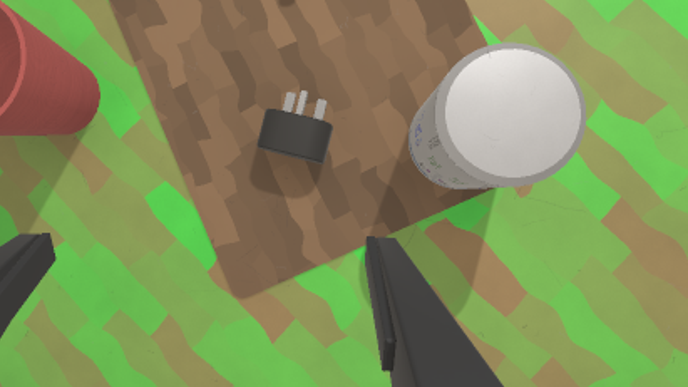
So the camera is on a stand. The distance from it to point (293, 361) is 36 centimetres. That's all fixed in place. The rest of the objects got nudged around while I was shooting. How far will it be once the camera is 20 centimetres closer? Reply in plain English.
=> That comes to 16 centimetres.
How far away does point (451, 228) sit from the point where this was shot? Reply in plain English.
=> That's 35.9 centimetres.
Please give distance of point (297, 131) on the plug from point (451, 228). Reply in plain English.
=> I get 12.4 centimetres.
